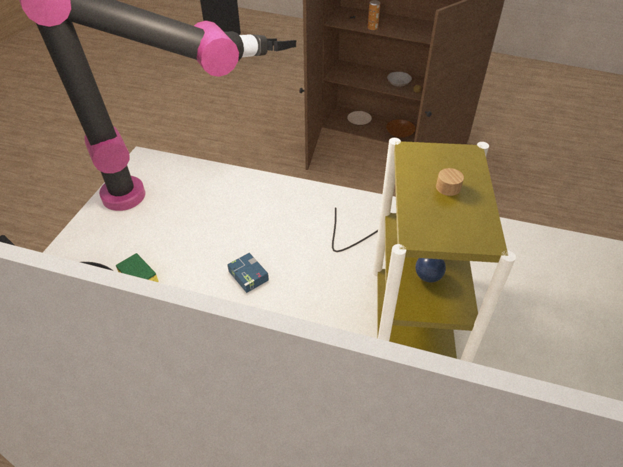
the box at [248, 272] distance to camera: 1265 millimeters
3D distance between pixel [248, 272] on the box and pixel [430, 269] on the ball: 474 millimeters
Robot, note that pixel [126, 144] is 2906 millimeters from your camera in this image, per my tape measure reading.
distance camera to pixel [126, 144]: 2906 millimeters
